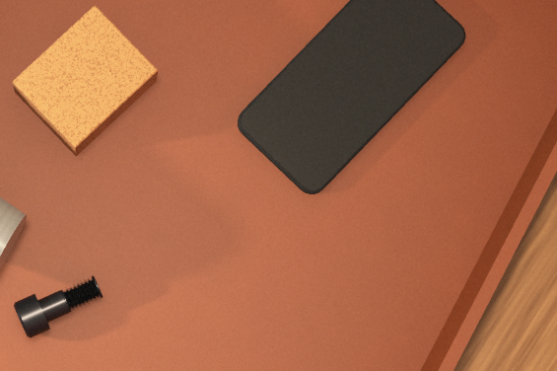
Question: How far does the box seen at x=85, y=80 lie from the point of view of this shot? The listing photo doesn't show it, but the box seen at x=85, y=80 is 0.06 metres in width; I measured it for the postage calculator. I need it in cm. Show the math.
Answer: Physical span = 6.0 cm (as stated)
Opposite edges: (42, 120), (129, 39)
Apparent span = √((129 − 42)² + (120 − 39)²) = 119 px
Focal length ≈ 1940 px
Distance from the camera = focal length × physical span / apparent span = 1940 × 6.0 / 119 = 97.8 cm
